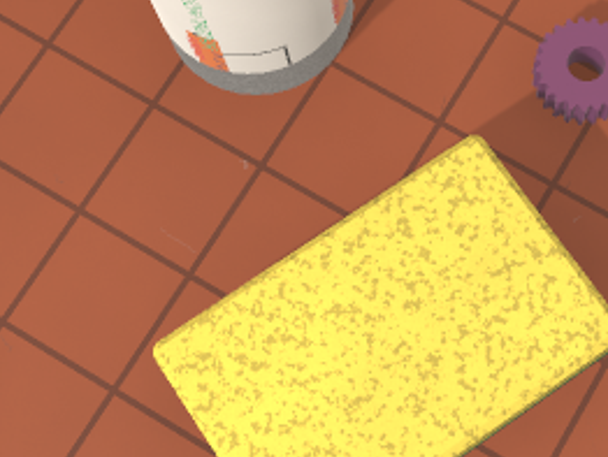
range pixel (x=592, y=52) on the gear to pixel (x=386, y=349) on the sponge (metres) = 0.101
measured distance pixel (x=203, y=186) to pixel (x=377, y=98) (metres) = 0.053
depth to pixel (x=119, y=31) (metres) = 0.343
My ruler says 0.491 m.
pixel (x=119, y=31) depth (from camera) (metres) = 0.491
